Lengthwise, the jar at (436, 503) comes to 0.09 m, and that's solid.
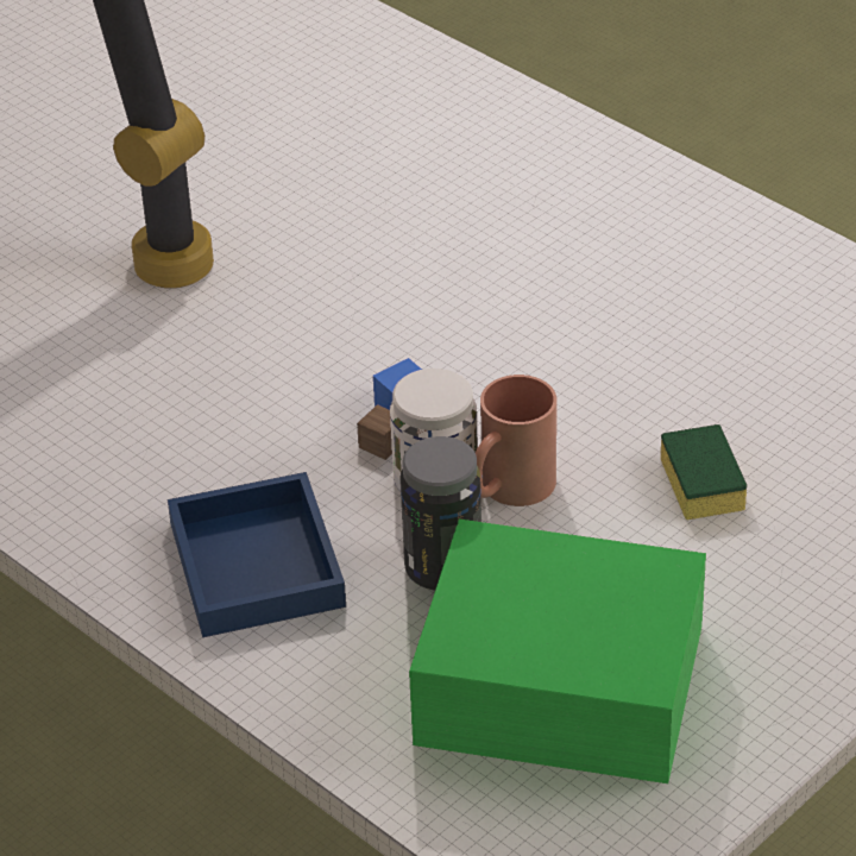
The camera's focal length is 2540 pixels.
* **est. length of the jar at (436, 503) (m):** 0.09
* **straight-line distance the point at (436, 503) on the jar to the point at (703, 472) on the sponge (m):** 0.2
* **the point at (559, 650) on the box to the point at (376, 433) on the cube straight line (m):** 0.28
